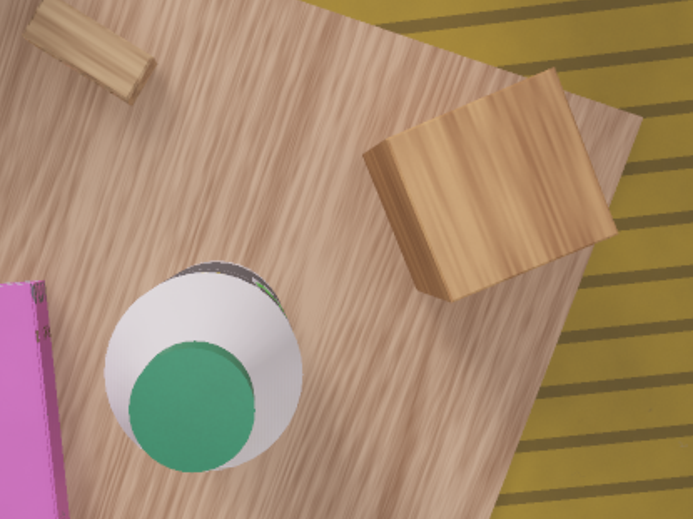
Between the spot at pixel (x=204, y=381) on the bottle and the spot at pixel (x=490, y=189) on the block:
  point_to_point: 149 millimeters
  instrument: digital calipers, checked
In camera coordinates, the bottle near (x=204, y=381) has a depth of 193 millimeters.
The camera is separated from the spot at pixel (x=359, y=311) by 365 millimeters.
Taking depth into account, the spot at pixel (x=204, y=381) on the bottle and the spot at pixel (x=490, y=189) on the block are 149 millimeters apart.
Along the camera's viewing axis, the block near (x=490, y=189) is 305 millimeters out.
